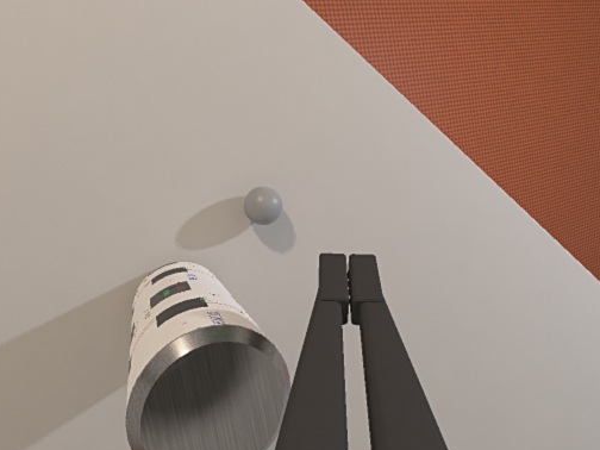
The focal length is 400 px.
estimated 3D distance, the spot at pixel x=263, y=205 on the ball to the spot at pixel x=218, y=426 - 136 mm.
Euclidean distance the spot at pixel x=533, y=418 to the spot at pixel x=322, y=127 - 349 mm.
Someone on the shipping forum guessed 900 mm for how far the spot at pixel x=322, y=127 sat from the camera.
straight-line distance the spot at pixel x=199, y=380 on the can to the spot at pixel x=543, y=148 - 1431 mm.
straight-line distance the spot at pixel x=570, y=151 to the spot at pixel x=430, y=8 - 705 mm.
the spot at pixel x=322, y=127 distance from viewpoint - 281 mm.
